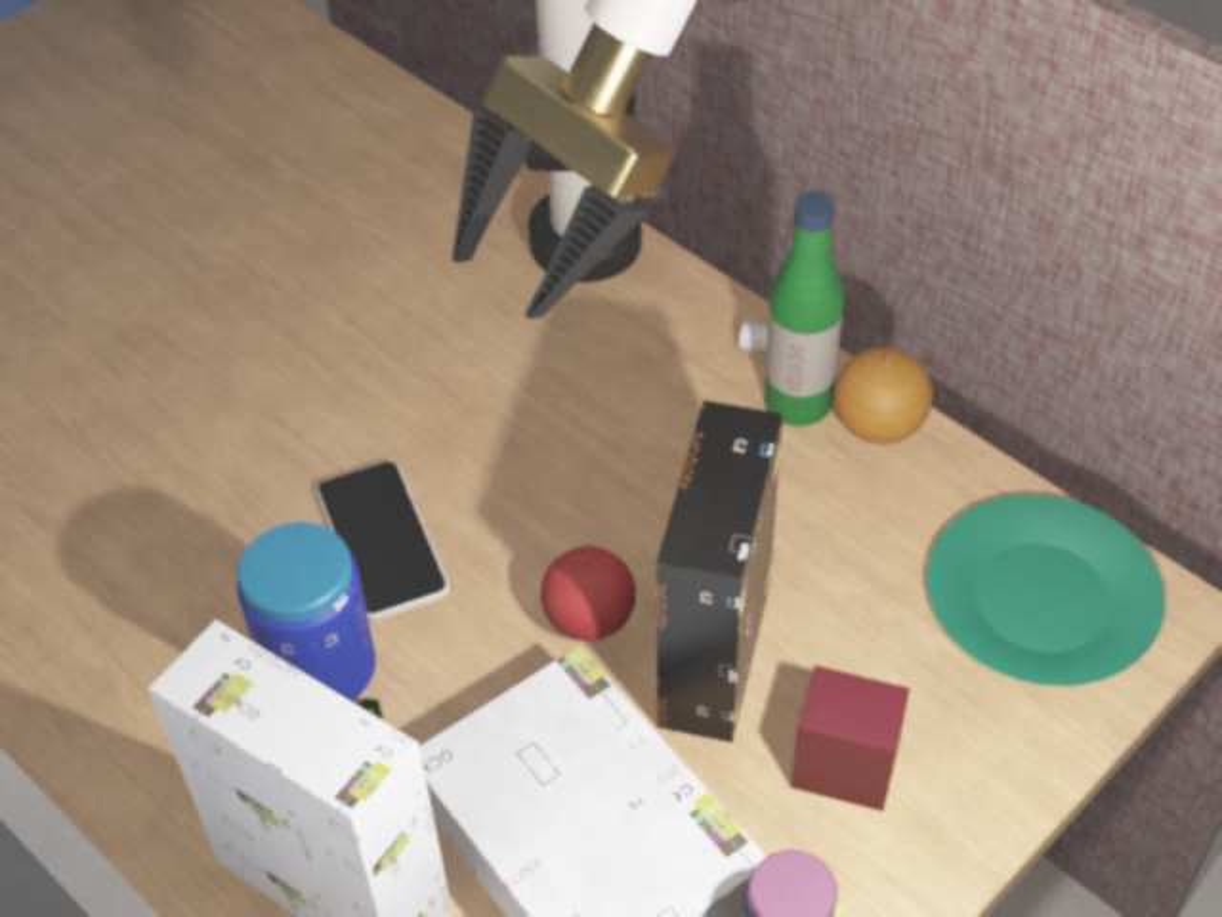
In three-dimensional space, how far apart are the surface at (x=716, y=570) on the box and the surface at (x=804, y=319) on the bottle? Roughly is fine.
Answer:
0.3 metres.
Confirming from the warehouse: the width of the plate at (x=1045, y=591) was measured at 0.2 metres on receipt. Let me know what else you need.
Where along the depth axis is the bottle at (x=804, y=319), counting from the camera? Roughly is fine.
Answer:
1.6 metres.
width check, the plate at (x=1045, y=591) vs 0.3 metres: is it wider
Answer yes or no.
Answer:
No.
